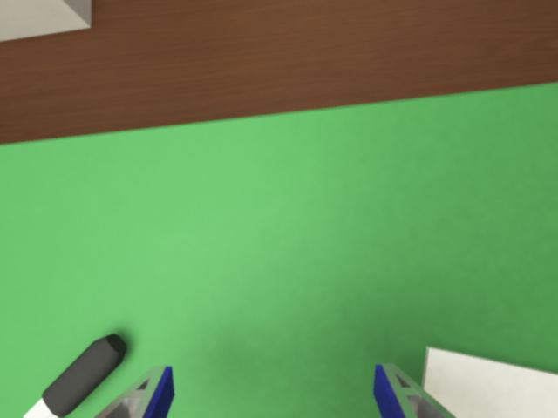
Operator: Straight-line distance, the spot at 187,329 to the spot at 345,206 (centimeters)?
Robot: 9.7 cm
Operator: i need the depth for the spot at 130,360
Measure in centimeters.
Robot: 16.4 cm
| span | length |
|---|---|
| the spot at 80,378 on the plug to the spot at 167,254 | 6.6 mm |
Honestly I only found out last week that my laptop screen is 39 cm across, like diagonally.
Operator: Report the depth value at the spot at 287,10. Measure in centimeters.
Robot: 103.5 cm
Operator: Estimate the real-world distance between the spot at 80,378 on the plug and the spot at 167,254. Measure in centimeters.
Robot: About 6.6 cm, going by the photo. Is 6.6 mm a typo?
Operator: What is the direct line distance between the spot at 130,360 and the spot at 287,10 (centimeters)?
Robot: 111.5 cm
